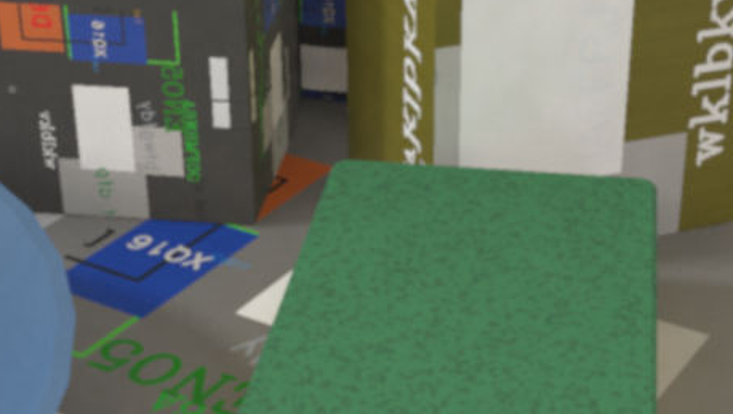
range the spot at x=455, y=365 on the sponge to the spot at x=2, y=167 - 15.9 centimeters
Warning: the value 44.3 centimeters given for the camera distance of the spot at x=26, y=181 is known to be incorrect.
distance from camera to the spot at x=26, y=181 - 41.1 centimeters
